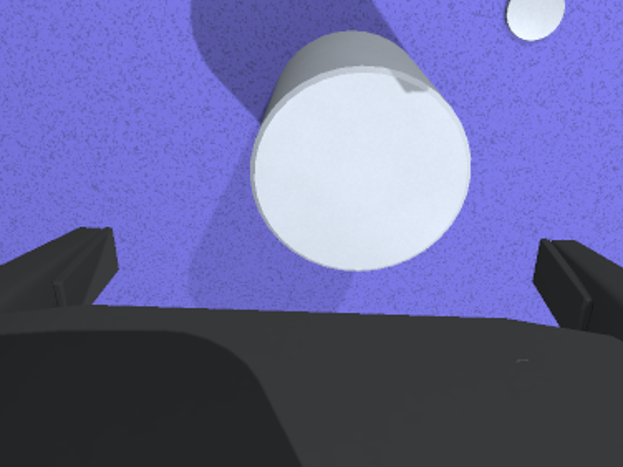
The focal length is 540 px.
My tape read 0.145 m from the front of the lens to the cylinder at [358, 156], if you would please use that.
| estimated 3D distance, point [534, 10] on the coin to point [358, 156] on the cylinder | 0.102 m |
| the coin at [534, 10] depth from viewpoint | 0.191 m |
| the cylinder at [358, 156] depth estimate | 0.145 m |
